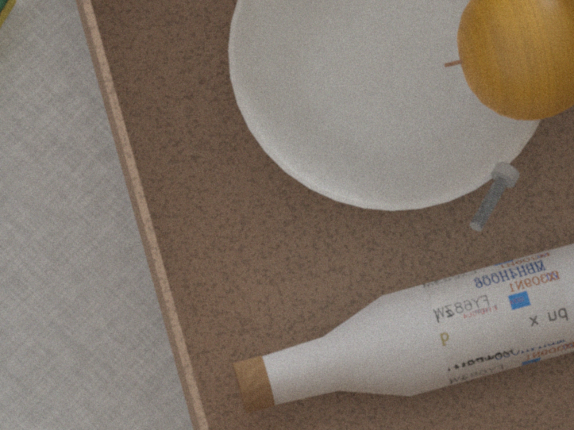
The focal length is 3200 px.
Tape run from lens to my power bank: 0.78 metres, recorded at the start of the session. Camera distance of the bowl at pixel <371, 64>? Approximately 1.9 metres
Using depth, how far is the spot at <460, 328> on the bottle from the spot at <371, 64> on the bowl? Approximately 0.19 metres
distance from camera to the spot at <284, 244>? Approximately 1.88 metres
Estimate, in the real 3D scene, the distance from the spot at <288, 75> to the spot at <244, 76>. Approximately 0.04 metres
